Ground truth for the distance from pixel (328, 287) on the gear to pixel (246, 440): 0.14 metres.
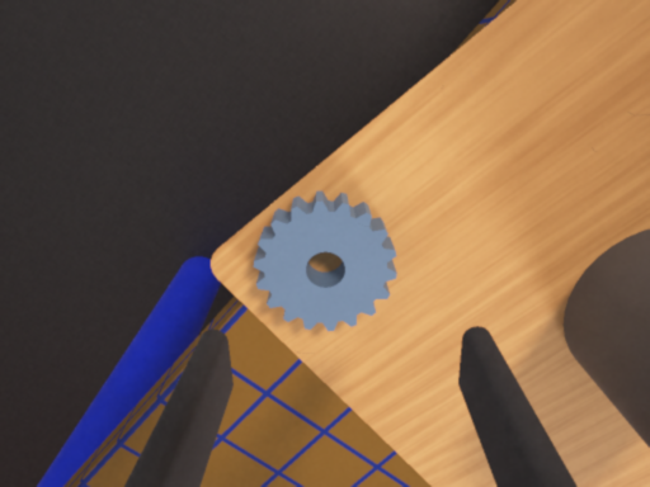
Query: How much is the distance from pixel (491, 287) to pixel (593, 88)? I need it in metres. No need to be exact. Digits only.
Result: 0.12
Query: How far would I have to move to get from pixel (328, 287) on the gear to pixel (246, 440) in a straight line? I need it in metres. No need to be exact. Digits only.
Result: 0.14
